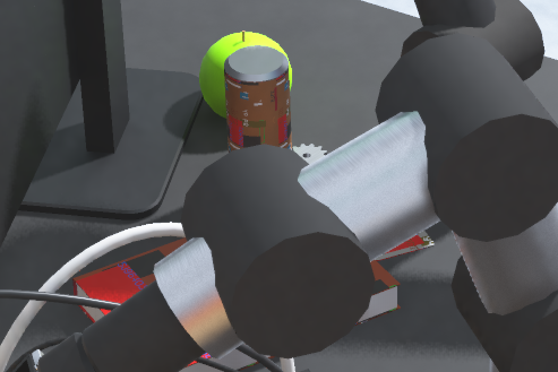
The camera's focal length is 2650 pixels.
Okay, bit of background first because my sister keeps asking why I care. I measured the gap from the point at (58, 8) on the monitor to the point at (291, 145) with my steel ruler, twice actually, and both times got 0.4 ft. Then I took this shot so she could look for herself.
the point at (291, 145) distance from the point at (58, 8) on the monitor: 0.4 ft
